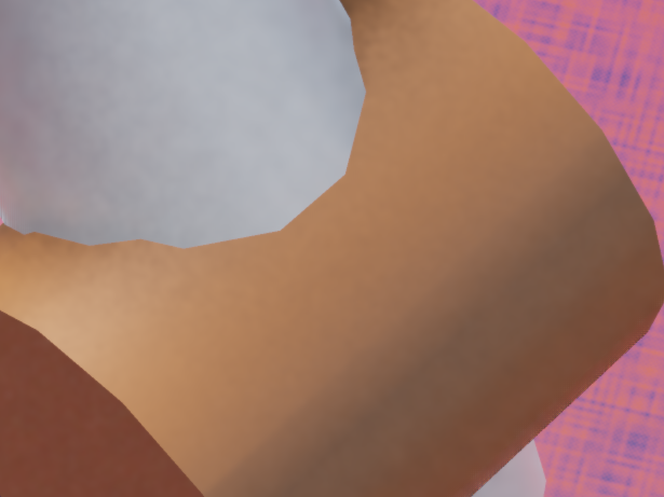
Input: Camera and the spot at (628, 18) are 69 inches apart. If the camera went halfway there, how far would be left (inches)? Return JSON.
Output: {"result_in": 34.5}
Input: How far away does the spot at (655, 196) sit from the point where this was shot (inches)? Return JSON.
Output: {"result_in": 67.8}
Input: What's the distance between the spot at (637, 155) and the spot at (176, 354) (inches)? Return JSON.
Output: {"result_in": 22.9}
